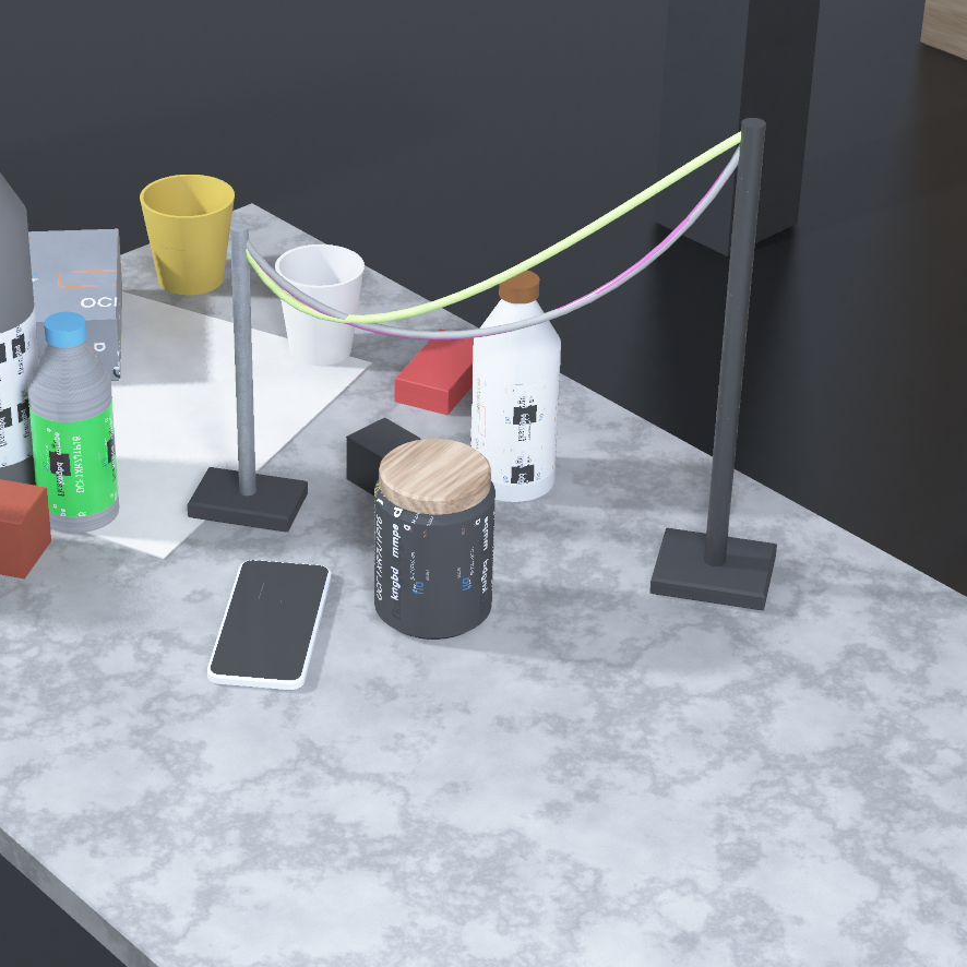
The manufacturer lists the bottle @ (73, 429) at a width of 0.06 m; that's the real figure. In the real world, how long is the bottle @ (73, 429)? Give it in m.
0.17 m.
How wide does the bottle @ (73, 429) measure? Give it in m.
0.06 m.
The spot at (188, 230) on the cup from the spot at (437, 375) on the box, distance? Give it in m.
0.27 m.
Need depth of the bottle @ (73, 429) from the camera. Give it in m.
1.83 m.
